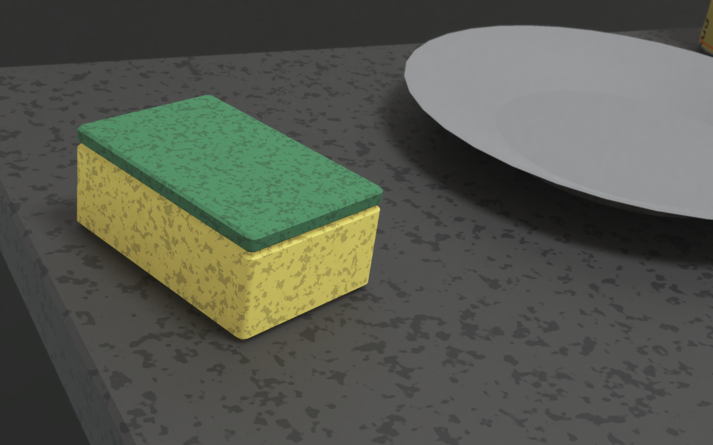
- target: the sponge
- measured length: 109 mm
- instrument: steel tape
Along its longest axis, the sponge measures 109 mm.
